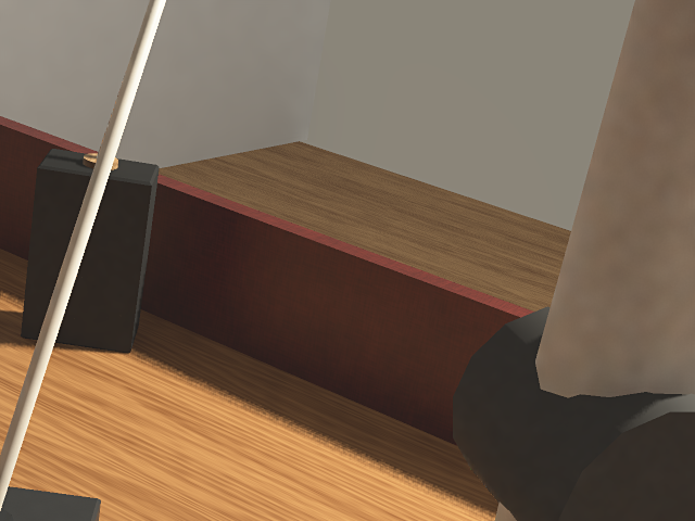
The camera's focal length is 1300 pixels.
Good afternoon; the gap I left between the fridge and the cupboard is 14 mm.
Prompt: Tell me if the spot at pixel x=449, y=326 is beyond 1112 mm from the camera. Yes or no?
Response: no

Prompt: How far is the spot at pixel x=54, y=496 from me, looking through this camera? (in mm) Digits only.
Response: 741

